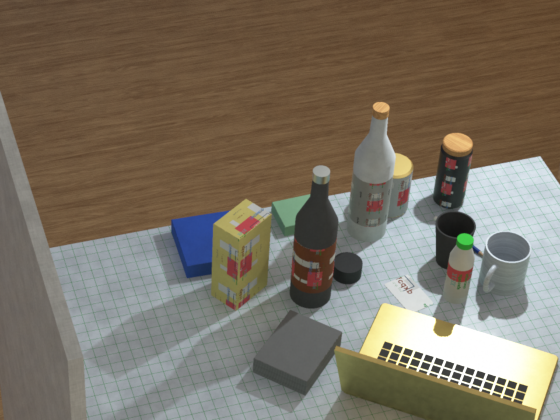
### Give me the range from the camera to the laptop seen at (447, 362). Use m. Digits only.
2.69

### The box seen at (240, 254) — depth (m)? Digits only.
2.68

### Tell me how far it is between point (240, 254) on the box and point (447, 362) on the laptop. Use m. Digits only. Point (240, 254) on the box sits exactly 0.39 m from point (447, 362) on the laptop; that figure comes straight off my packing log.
0.39

